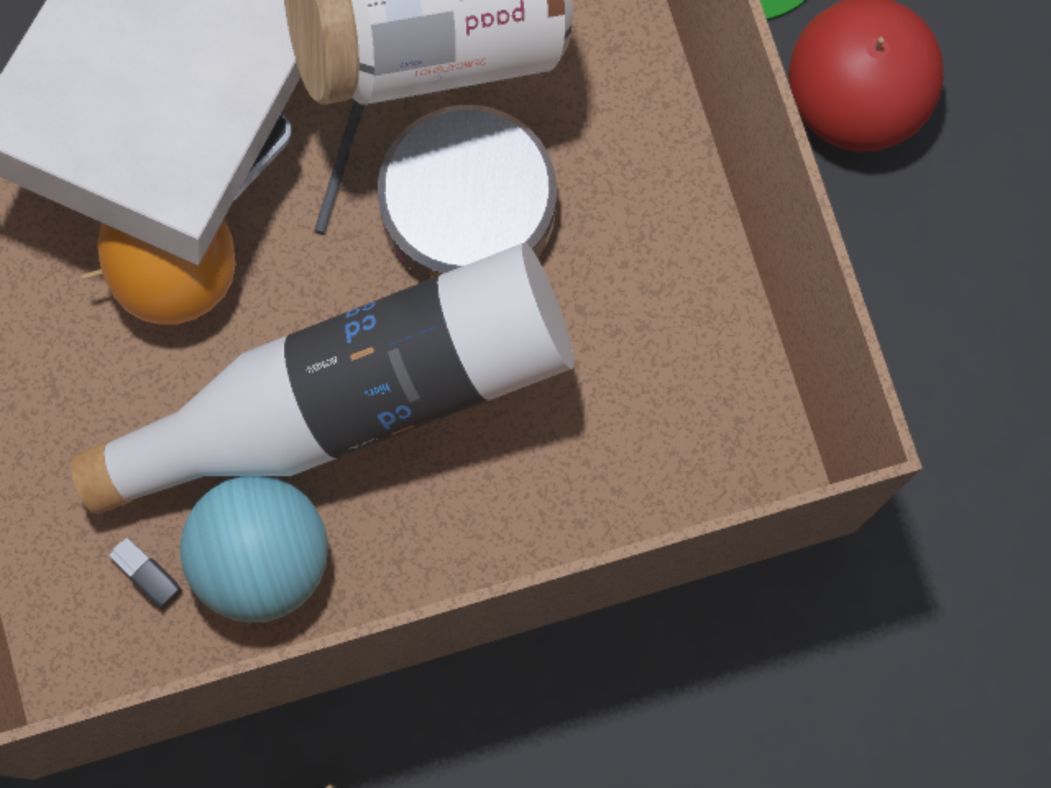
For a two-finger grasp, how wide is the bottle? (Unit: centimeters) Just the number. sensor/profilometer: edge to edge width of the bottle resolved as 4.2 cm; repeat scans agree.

4.2

